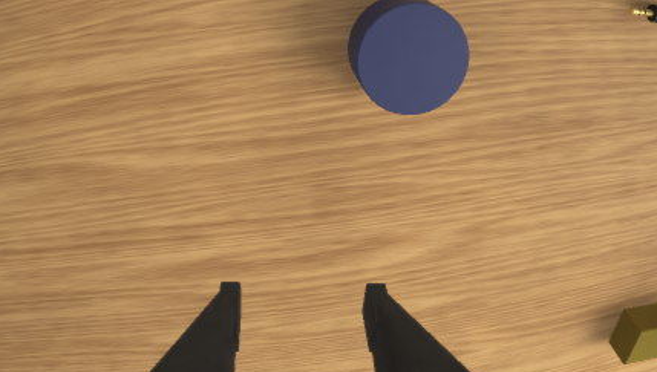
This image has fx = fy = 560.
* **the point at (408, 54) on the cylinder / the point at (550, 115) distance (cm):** 9.5
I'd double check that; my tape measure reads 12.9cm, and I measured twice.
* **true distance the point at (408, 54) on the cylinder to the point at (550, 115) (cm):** 12.9
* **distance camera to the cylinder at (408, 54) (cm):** 30.1
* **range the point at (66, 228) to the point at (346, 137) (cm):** 20.1
